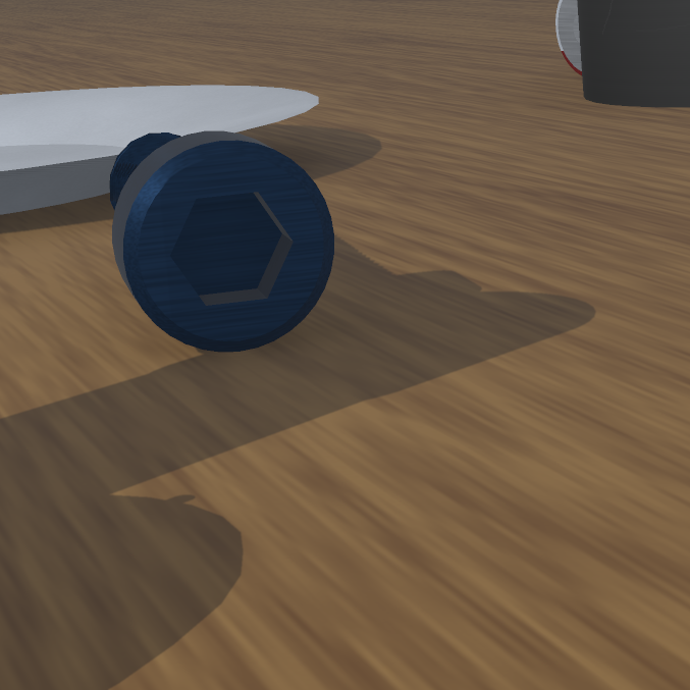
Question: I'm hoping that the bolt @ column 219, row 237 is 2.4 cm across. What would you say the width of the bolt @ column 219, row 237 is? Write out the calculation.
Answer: Depth ≈ 30.1 cm
Opposite edges: (113, 245), (334, 237)
Size in the image = sqrt((334 - 113)^2 + (245 - 237)^2) = 221 px
Focal length ≈ 2070 px
Real size = depth * size in the image / focal length = 30.1 * 221 / 2070 = 3.2 cm
